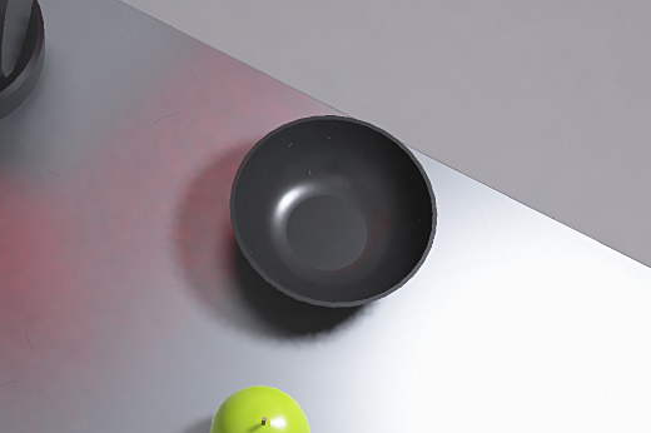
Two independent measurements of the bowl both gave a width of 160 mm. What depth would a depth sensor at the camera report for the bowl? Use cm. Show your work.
Actual size ≈ 16.0 cm (given)
Edge pixels: (230, 211), (436, 211)
Size in the image = 436 - 230 = 206 px
Focal length ≈ 1690 px
Depth = focal length * actual size / size in the image = 1690 * 16.0 / 206 = 131.3 cm
